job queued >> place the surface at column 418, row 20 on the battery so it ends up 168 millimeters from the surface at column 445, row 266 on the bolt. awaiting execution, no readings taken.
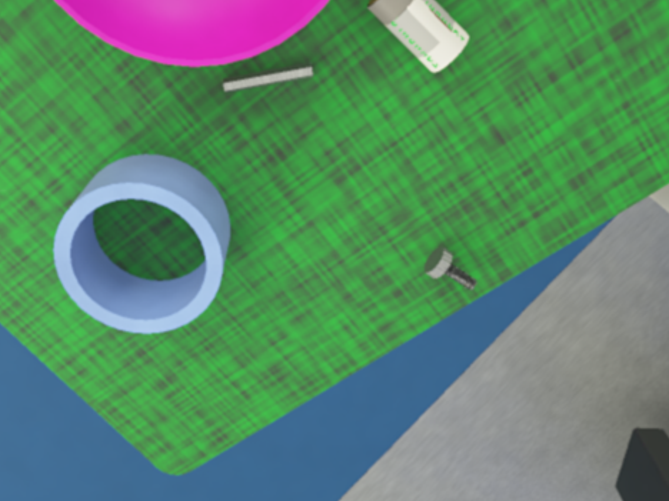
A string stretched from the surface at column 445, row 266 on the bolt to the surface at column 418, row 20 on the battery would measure 147 millimeters.
